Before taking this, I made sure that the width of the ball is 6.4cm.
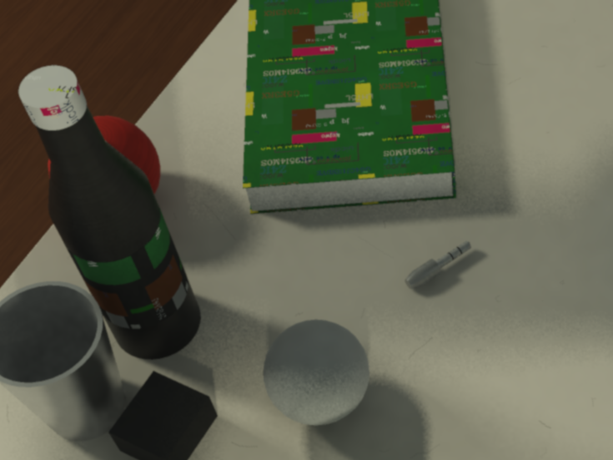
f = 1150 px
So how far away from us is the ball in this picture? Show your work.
Real size ≈ 6.4 cm, as given
Edge pixels: (263, 372), (369, 372)
Size in pixels = 369 - 263 = 106 px
Distance = focal length * real size / size in pixels = 1150 * 6.4 / 106 = 69.4 cm
